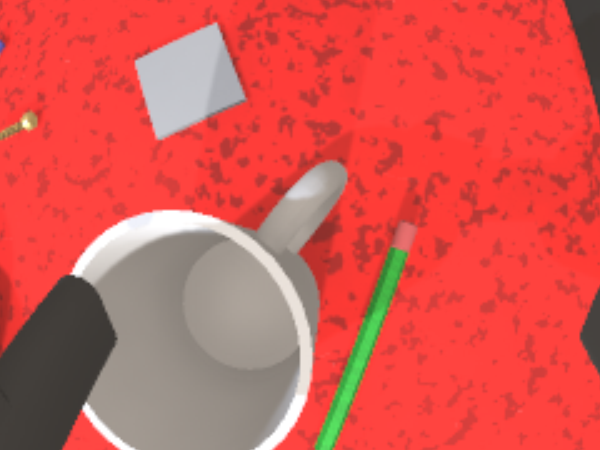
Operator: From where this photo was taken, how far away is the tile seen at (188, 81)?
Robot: 8.6 inches.
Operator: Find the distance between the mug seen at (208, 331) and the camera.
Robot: 8.2 inches.
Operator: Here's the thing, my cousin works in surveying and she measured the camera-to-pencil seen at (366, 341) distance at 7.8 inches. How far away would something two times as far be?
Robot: 15.6 inches.
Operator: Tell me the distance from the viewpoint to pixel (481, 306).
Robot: 8.1 inches.
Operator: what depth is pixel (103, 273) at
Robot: 4.7 inches.
